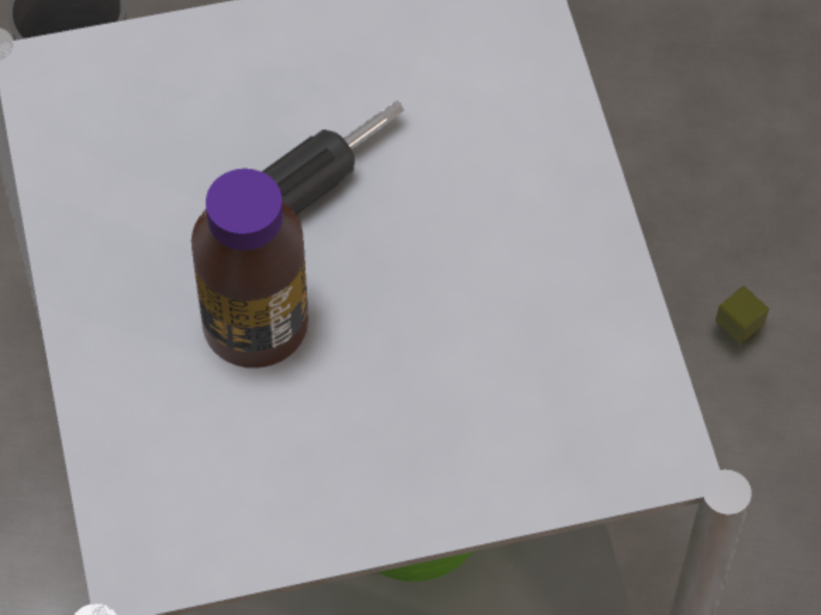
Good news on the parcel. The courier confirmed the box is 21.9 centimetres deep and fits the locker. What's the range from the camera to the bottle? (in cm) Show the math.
Actual span ≈ 4.4 cm
Edge pixels: (195, 272), (304, 264)
Span in the image = √((304 − 195)² + (272 − 264)²) = 109 px
Focal length ≈ 2480 px
Depth = focal length × actual span / span in the image = 2480 × 4.4 / 109 = 100.1 cm
